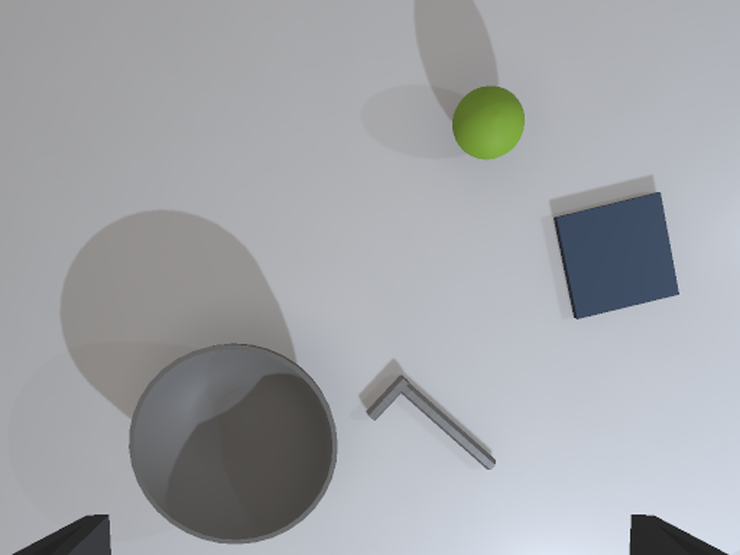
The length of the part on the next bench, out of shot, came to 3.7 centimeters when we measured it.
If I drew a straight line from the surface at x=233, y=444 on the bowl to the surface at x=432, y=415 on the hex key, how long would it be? around 13.6 centimeters
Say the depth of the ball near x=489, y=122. around 30.1 centimeters
